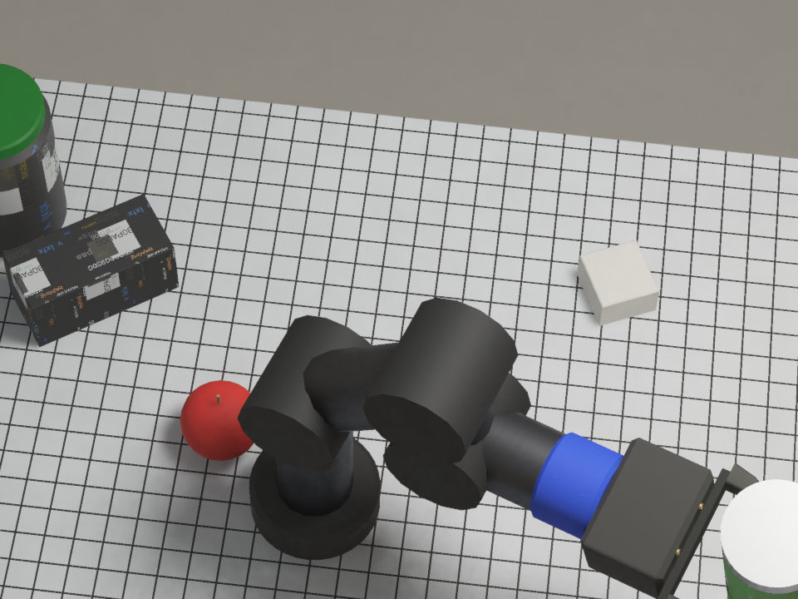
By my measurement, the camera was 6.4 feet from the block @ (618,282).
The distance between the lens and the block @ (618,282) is 6.4 feet.
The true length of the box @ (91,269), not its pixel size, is 0.4 feet.
